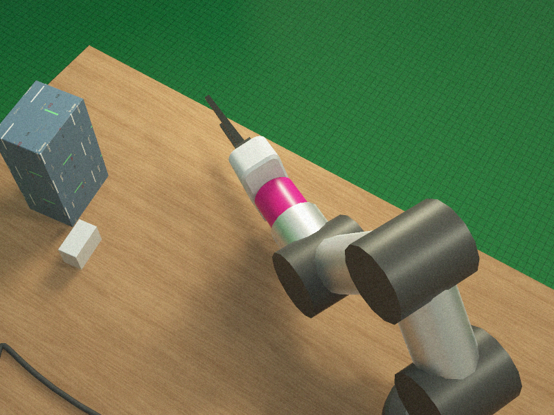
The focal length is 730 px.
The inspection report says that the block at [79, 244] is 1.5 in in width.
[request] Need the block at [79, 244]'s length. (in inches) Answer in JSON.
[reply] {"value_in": 2.2}
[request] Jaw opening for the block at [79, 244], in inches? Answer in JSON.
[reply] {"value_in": 1.5}
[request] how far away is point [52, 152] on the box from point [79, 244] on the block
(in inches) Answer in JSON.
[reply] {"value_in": 5}
